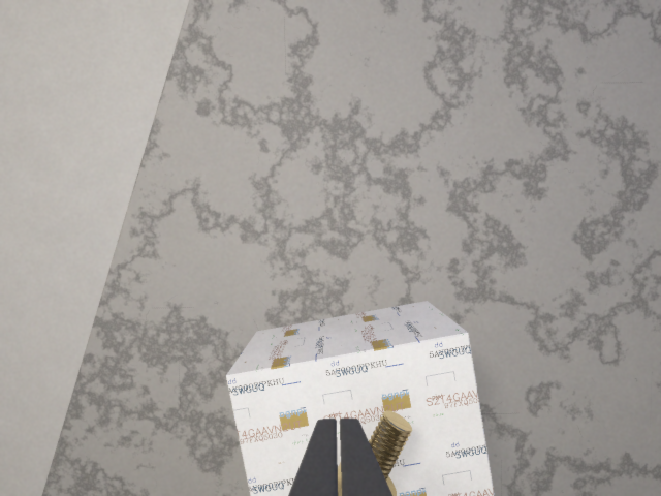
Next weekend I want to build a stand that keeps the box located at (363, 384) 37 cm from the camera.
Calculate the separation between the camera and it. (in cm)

About 19.2 cm

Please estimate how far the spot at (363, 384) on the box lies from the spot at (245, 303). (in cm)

About 11.8 cm

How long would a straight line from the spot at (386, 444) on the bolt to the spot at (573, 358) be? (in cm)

About 18.9 cm

